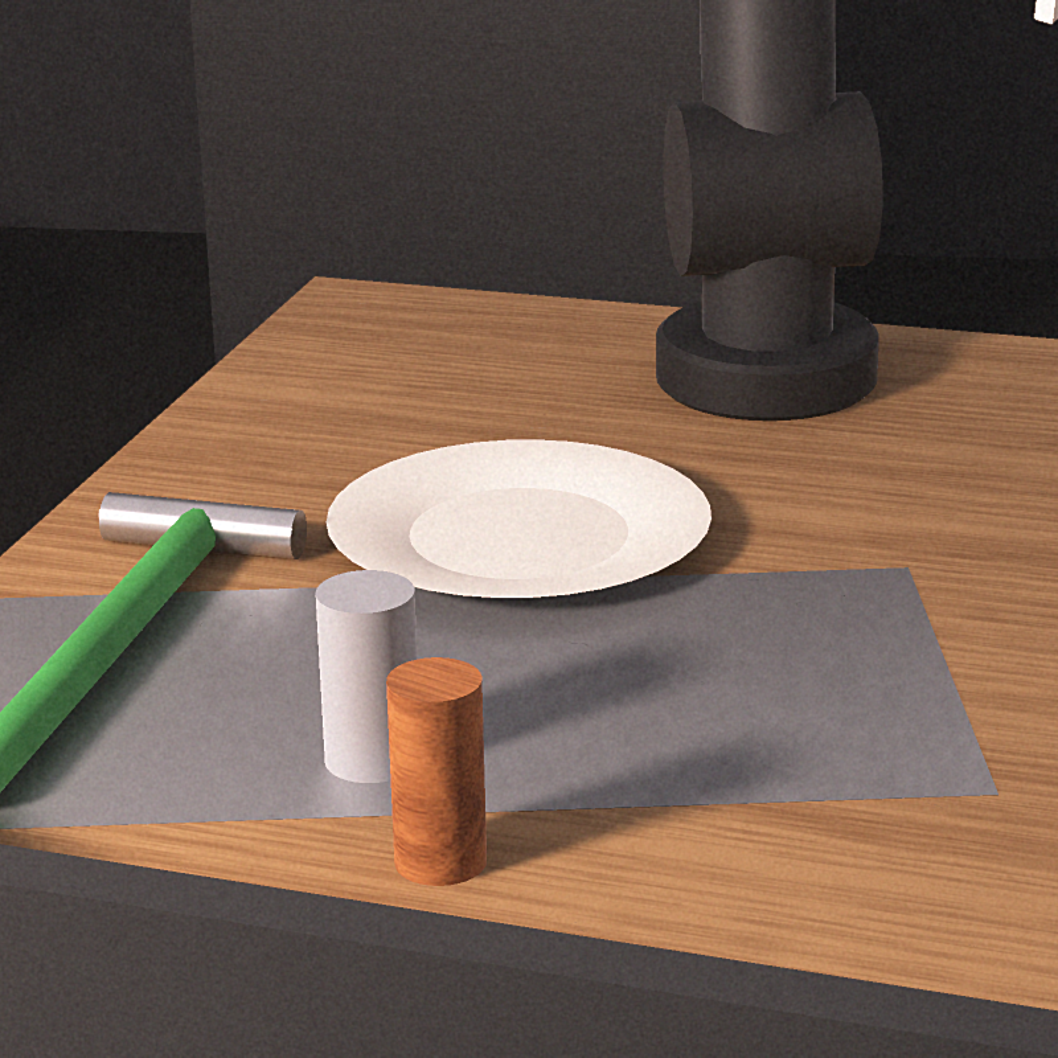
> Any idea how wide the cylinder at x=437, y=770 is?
39 millimetres
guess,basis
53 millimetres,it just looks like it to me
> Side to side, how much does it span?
39 millimetres
